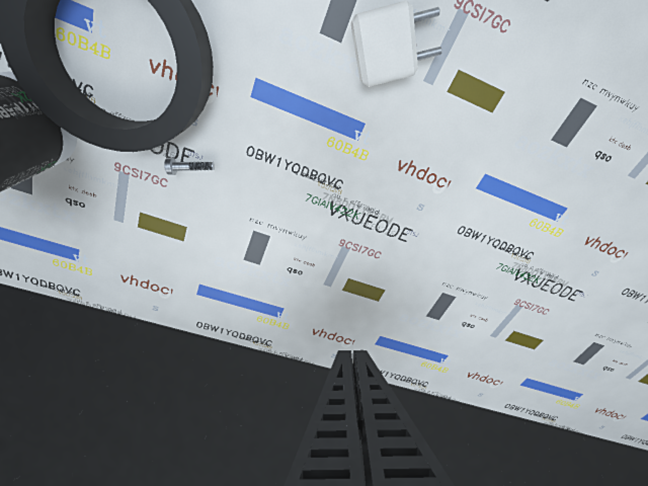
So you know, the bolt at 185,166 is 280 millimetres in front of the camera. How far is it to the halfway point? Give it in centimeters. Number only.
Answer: 14
